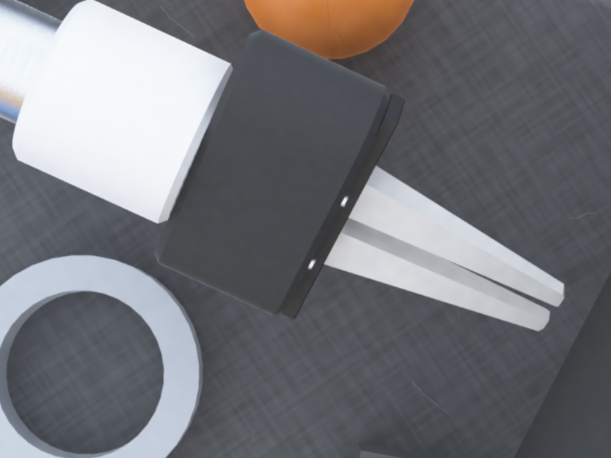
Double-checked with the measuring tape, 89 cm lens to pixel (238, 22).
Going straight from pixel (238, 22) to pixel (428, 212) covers 22.3 cm.
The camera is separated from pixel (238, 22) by 89 cm.
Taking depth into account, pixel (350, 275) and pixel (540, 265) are 12 cm apart.
